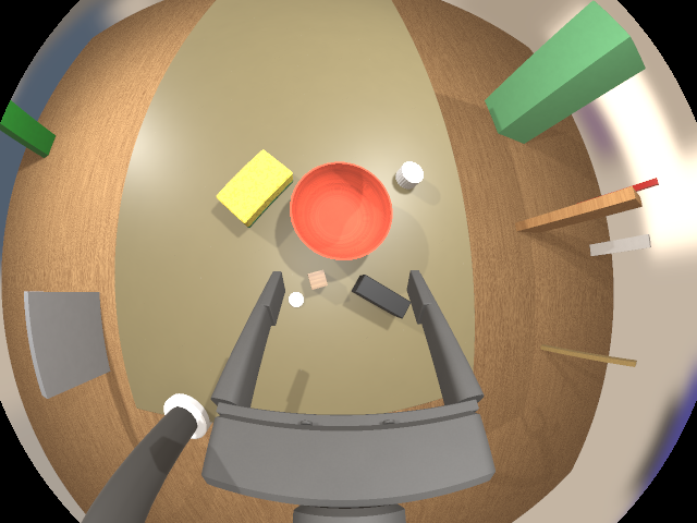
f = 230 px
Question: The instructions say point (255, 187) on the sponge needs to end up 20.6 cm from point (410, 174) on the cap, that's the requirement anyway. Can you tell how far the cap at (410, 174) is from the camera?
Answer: That's 36.9 cm.

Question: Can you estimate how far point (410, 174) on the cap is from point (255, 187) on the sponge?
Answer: The distance is about 25.2 cm.

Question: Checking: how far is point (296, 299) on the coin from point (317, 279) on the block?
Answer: Straight line: 4.8 cm.

